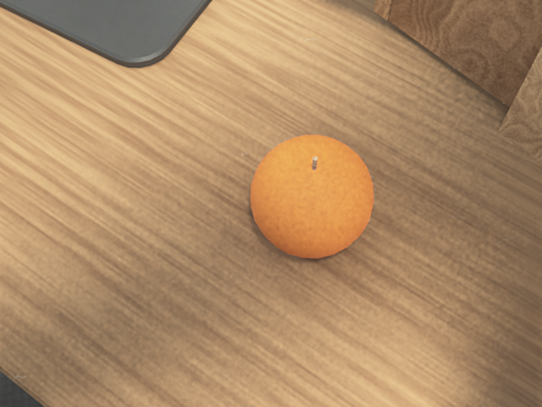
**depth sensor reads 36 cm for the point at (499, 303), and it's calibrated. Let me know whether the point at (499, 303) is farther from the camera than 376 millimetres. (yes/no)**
No.

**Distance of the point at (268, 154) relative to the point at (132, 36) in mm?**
~141 millimetres.

